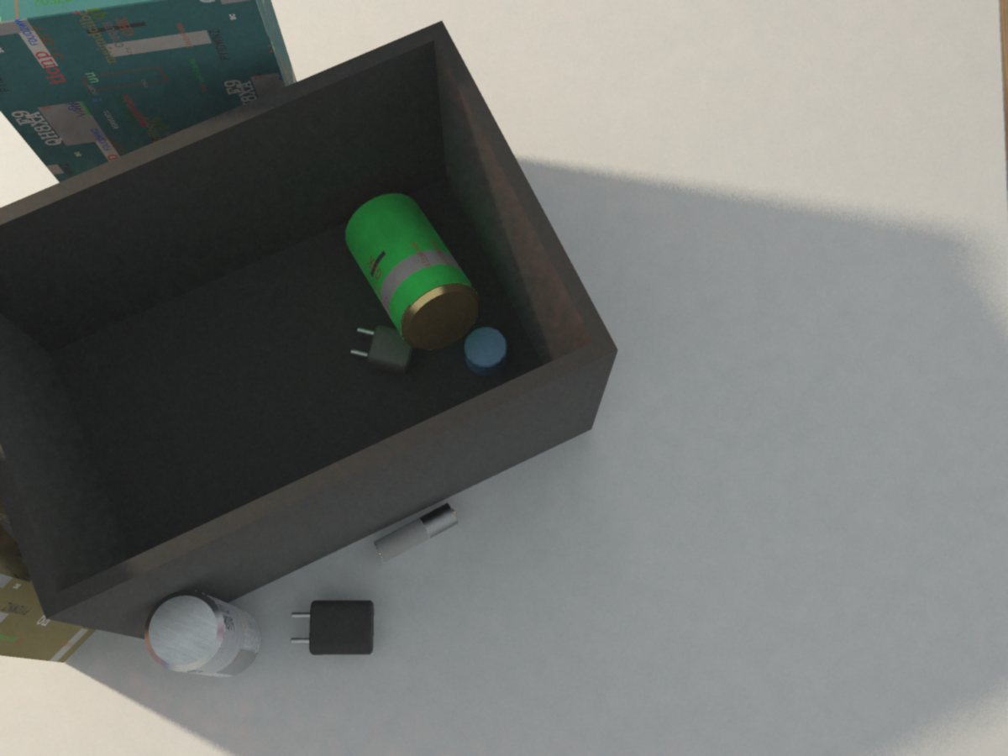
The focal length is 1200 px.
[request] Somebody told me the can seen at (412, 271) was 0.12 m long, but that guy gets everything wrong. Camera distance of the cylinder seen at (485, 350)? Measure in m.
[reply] 0.954
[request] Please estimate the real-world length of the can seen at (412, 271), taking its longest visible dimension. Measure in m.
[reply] 0.133
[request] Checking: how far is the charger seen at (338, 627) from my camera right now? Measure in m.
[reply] 0.902
